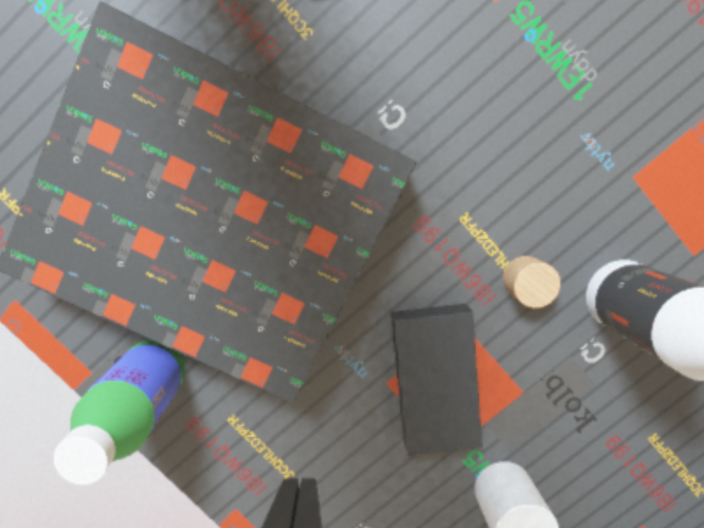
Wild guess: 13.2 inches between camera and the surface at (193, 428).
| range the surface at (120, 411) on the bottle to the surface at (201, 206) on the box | 5.5 inches |
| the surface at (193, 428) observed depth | 18.2 inches |
